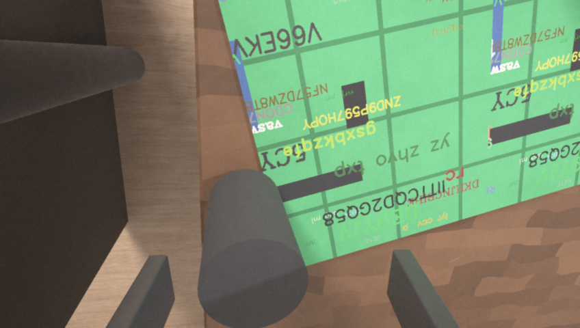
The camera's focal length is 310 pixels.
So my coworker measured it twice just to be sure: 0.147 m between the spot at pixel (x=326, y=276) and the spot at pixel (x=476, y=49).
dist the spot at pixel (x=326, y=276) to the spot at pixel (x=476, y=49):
0.147 m
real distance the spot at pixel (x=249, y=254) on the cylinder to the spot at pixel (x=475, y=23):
0.15 m
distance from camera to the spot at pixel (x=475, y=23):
0.149 m
